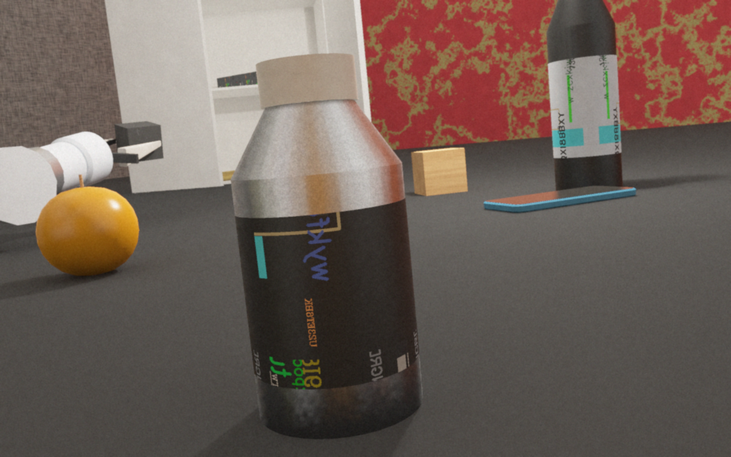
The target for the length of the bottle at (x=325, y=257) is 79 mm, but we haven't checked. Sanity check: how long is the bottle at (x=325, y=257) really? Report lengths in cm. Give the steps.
Distance from the camera ≈ 19.2 cm
Edge pixels: (304, 55), (344, 437)
Size in the image = √((344 - 304)² + (437 - 55)²) = 384 px
Focal length ≈ 680 px
Actual size = distance from the camera × size in the image / focal length = 19.2 × 384 / 680 = 10.8 cm
